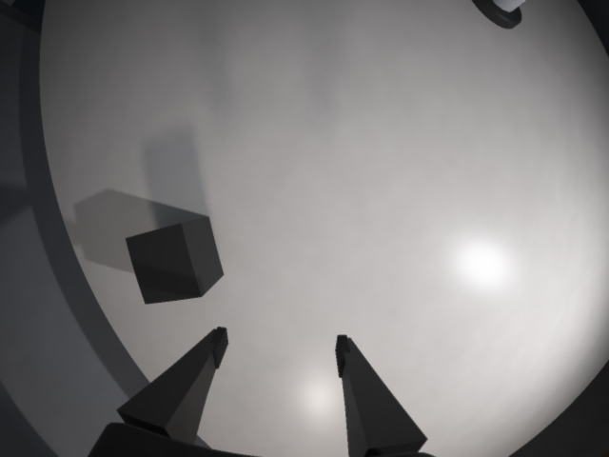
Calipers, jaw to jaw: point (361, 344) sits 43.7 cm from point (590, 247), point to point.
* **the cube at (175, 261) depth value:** 18.2 cm
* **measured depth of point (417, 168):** 23.1 cm
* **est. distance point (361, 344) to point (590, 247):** 43.7 cm
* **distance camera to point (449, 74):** 21.7 cm
